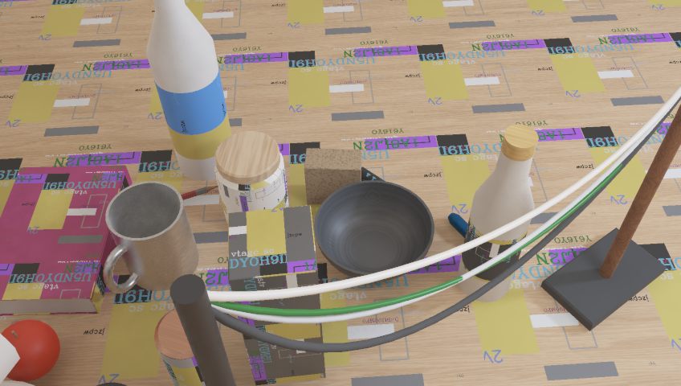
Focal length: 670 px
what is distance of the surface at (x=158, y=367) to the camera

70.7 cm, roughly.

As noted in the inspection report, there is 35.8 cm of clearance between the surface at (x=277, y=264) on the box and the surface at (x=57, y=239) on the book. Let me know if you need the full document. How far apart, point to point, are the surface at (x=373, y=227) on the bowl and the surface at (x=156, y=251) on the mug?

25.8 cm

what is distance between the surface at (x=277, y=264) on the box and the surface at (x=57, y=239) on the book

Straight line: 35.8 cm.

